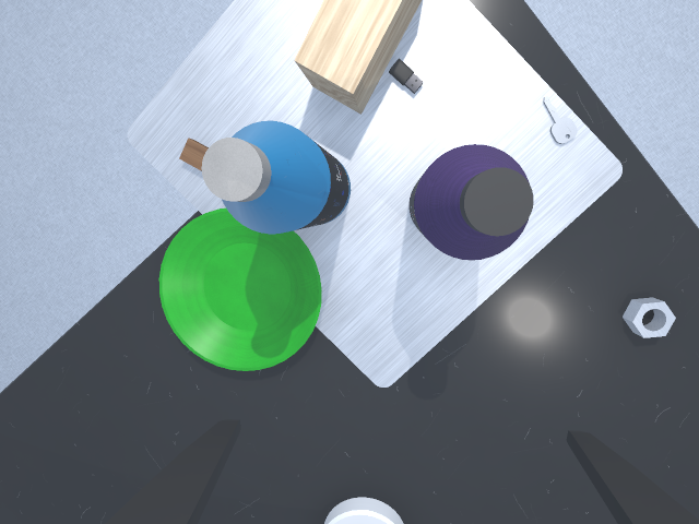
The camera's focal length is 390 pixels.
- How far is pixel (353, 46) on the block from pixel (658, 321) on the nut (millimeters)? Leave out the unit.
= 358
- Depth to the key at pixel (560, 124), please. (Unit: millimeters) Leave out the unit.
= 337
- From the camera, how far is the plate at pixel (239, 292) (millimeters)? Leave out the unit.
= 396
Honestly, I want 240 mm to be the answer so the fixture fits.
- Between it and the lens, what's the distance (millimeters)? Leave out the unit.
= 396
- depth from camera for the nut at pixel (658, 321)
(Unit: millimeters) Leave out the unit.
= 346
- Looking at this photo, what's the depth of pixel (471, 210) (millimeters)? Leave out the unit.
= 171
